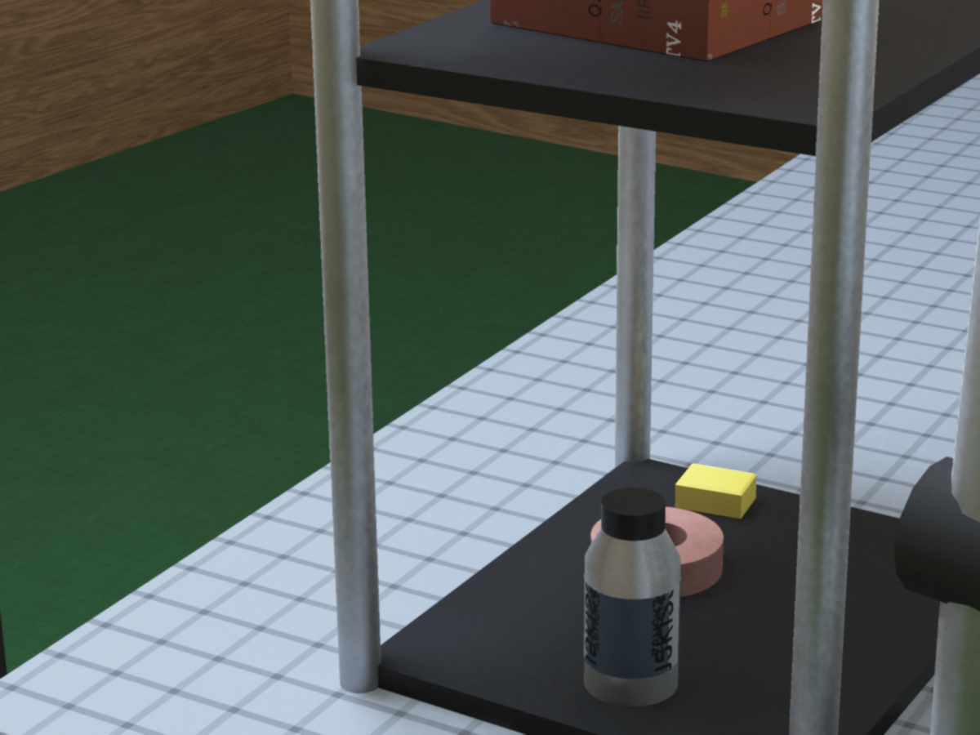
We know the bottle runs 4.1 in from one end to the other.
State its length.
4.1 in

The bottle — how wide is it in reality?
1.8 in

